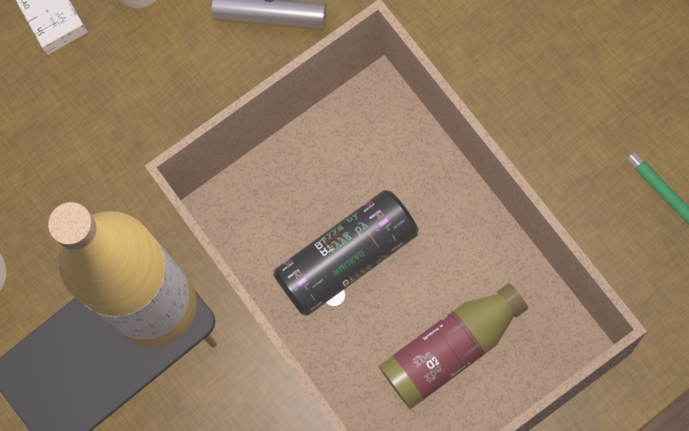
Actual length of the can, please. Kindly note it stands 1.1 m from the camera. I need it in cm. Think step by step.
Distance from the camera = 110.0 cm, as given
Opposite edges: (287, 295), (406, 209)
Apparent span = sqrt((406 - 287)^2 + (295 - 209)^2) = 147 px
Focal length ≈ 1500 px
Actual span = distance from the camera * apparent span / focal length = 110.0 * 147 / 1500 = 10.8 cm
